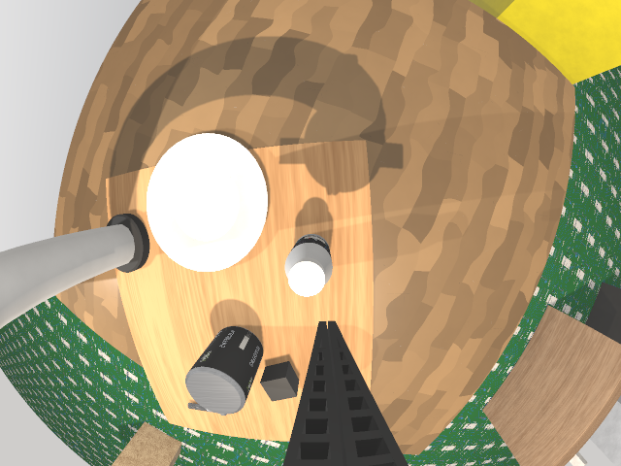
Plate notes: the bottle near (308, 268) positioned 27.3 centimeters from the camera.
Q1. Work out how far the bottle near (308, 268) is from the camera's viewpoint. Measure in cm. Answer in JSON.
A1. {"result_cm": 27.3}

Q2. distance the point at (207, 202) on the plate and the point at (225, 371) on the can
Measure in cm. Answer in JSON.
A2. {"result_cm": 28.3}

